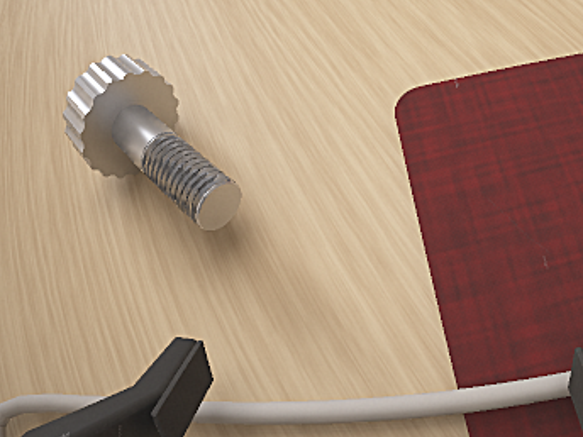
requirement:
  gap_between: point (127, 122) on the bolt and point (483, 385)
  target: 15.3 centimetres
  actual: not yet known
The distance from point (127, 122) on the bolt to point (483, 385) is 12.5 centimetres.
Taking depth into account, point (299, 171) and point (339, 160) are 1.3 centimetres apart.
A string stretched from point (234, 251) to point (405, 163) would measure 5.7 centimetres.
